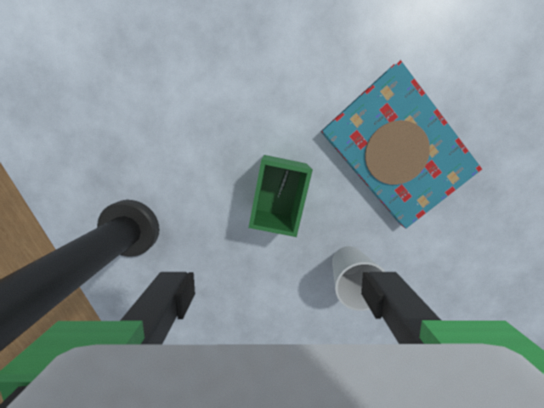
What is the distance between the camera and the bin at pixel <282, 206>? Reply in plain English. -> The range from the camera to the bin at pixel <282, 206> is 16.9 inches.
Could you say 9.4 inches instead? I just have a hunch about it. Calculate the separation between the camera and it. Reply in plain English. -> The distance between the lens and the bin at pixel <282, 206> is 16.9 inches.
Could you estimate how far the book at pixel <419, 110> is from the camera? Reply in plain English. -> The book at pixel <419, 110> is at a depth of 14.7 inches.
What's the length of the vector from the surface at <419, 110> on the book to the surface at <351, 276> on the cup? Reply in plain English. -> Going straight from the surface at <419, 110> on the book to the surface at <351, 276> on the cup covers 10.4 inches.
